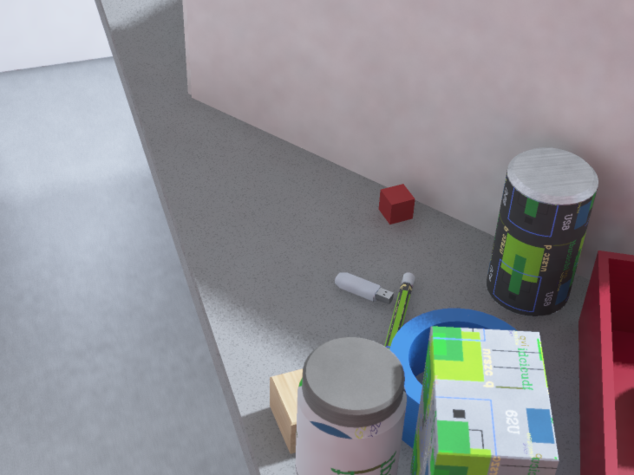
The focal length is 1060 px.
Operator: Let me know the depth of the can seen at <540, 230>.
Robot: approx. 77 centimetres
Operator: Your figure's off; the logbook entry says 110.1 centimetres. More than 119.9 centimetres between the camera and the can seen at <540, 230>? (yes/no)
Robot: no
